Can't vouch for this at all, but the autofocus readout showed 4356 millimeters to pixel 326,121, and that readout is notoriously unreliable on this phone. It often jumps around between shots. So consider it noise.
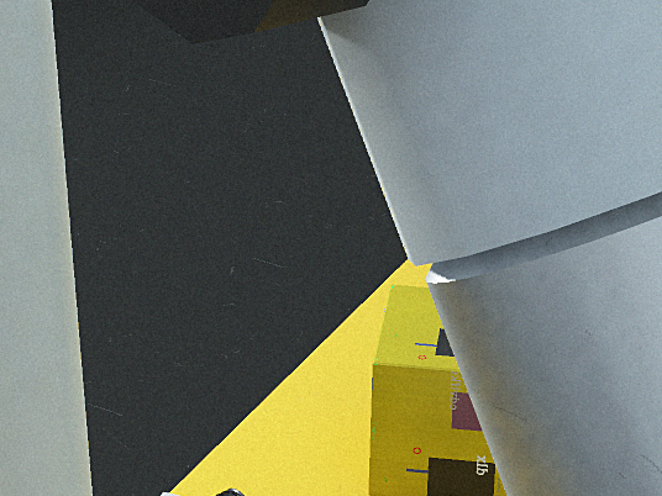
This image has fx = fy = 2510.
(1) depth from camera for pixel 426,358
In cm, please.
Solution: Estimated at 112.8 cm.
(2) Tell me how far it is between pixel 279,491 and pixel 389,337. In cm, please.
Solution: 9 cm
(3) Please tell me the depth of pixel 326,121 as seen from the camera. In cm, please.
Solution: I'd say 323.6 cm.
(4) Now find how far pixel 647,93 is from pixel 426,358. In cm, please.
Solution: They're about 82.1 cm apart.
